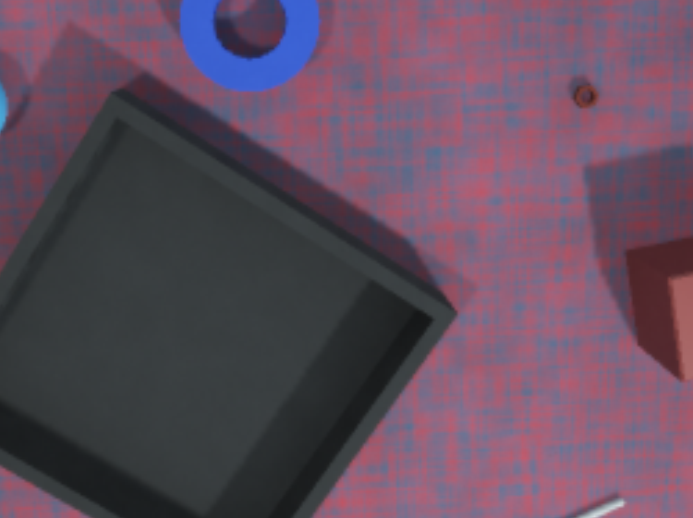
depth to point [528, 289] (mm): 448
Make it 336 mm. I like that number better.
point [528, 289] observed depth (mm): 448
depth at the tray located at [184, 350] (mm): 437
